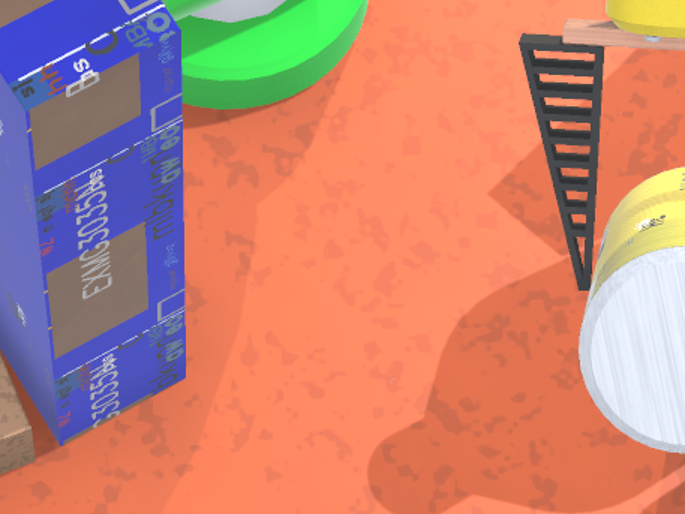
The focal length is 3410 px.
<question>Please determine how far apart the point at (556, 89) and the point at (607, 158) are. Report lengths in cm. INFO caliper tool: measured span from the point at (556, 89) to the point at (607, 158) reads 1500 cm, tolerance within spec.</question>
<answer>About 39.8 cm, going by the photo. Is 1500 cm a typo?</answer>
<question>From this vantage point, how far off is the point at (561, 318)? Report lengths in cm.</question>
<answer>145.5 cm</answer>
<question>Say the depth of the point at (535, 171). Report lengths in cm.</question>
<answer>148.3 cm</answer>
